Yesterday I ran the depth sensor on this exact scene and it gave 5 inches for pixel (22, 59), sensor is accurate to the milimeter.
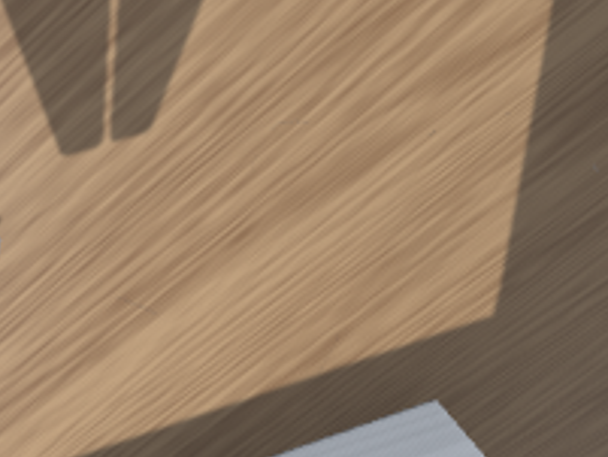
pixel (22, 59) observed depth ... 5 inches
